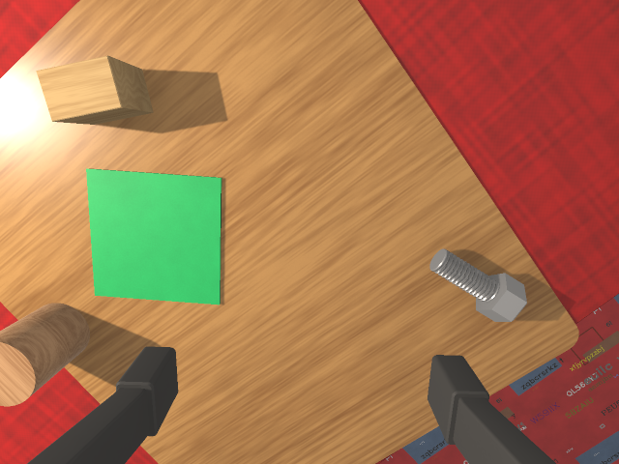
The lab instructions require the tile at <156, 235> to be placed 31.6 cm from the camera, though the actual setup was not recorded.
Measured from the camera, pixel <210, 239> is 24.8 cm away.
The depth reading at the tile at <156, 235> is 24.9 cm.
